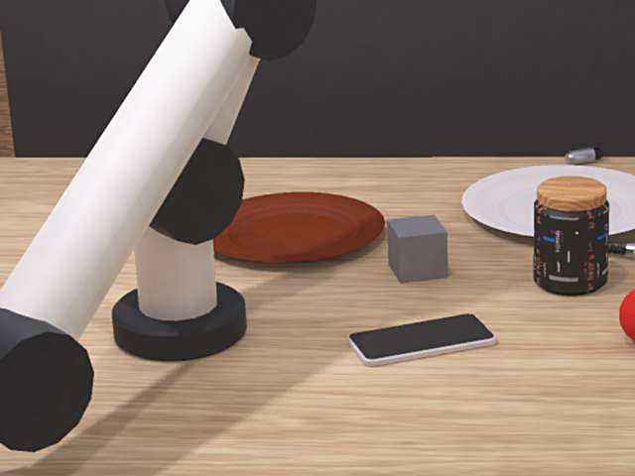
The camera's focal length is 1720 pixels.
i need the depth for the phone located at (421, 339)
around 1.8 m
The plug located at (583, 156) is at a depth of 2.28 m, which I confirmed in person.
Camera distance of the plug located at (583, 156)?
2.28 m
